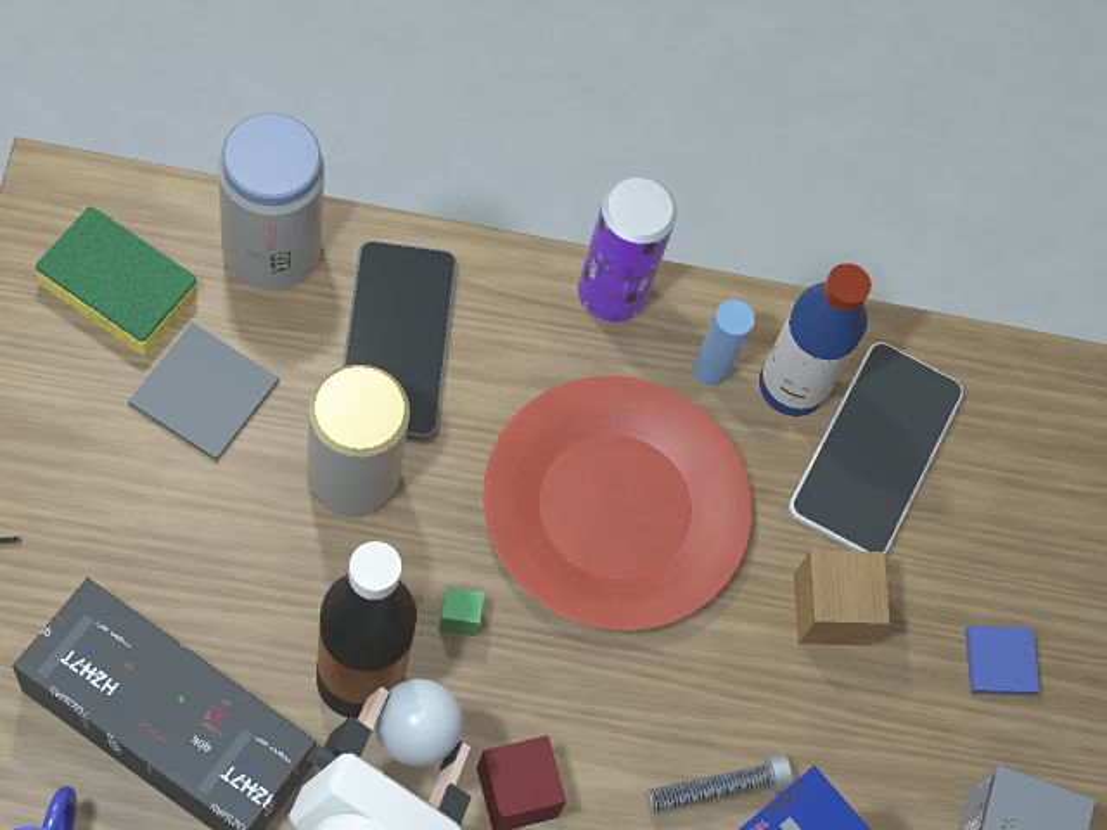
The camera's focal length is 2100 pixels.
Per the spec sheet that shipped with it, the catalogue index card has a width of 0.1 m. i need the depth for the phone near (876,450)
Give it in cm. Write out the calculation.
Real span: about 7.8 cm
Endpoints: (828, 426), (924, 474)
Apparent span = sqrt((924 - 828)^2 + (474 - 426)^2) = 107 px
Depth = focal length * real span / apparent span = 2100 * 7.8 / 107 = 153.1 cm
